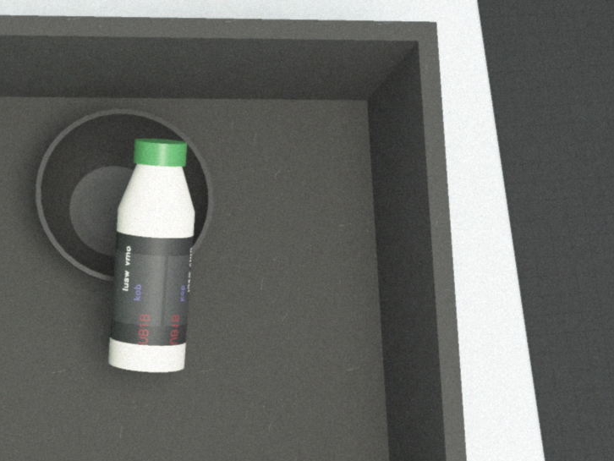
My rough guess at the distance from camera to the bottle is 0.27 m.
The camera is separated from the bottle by 1.34 m.
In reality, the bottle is 0.04 m wide.
